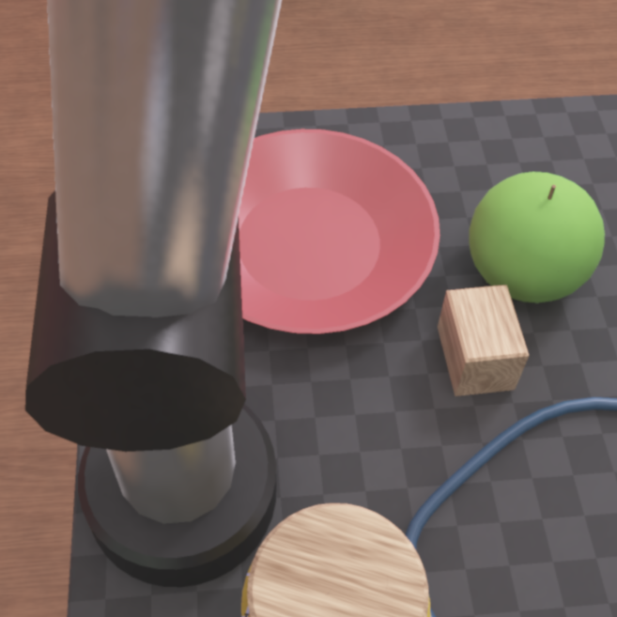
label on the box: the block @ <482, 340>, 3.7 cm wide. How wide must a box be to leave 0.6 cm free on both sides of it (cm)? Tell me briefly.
It works out to 4.9 cm.

